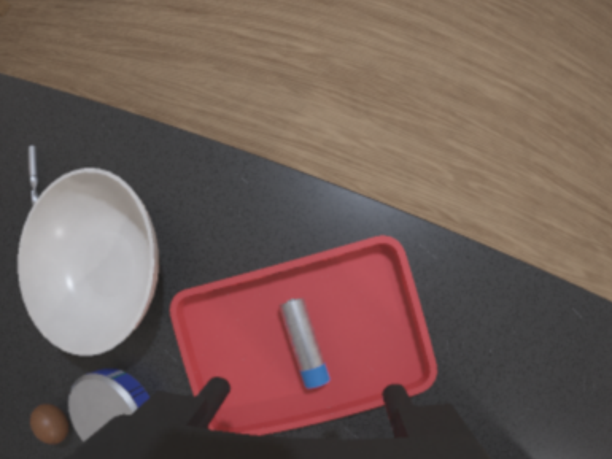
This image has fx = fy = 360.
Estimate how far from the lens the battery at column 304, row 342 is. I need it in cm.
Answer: 26.1 centimetres
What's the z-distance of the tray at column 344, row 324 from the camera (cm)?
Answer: 28.1 centimetres
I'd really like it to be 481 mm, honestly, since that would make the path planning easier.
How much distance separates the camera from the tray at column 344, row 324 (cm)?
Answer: 28.1 centimetres
